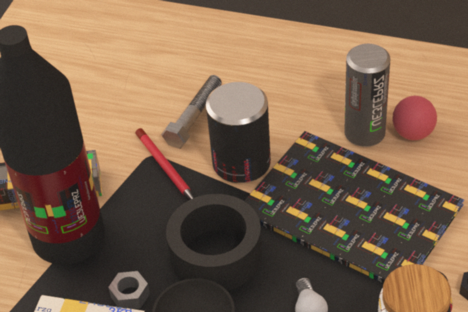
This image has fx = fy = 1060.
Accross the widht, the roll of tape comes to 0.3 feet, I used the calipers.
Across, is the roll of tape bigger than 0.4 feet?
nope
